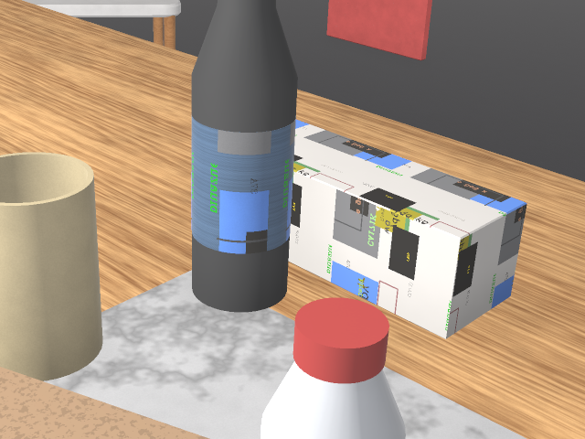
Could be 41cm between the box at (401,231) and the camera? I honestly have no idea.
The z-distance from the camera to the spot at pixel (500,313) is 55cm.
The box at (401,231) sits 52cm from the camera.
